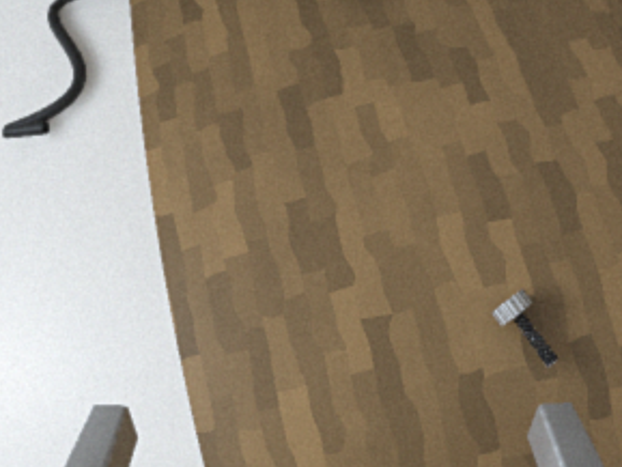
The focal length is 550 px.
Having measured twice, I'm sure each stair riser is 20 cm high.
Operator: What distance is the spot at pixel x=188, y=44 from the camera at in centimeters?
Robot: Looks like 24.7 cm.
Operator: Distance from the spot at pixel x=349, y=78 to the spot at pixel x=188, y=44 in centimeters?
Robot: 8.1 cm
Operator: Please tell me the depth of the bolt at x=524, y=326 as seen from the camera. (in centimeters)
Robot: Depth: 17.8 cm.
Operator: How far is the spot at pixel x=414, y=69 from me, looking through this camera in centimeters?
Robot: Around 22.2 cm.
